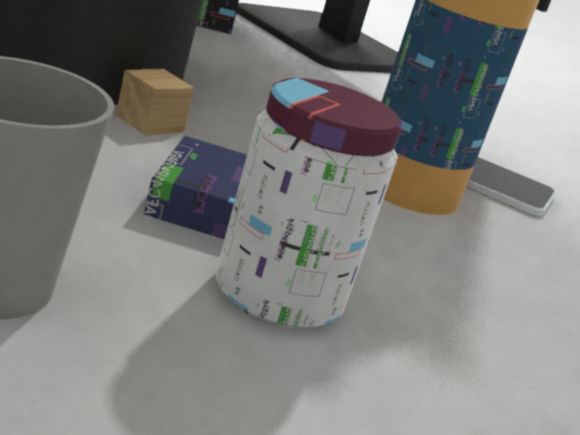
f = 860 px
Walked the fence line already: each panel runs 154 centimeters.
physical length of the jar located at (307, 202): 14 centimeters.
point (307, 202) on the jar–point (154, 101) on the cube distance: 26 centimeters.
